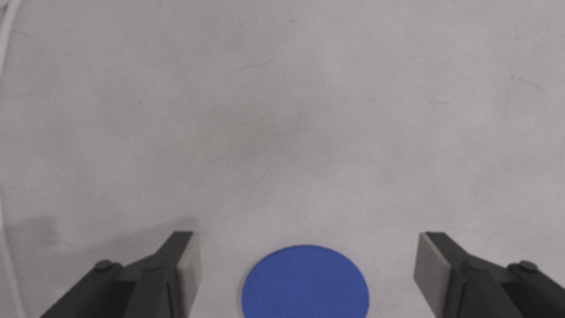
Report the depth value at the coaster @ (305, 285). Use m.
0.244
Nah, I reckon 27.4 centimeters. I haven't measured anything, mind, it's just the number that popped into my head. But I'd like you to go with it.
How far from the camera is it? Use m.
0.244
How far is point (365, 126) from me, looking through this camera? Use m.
0.212
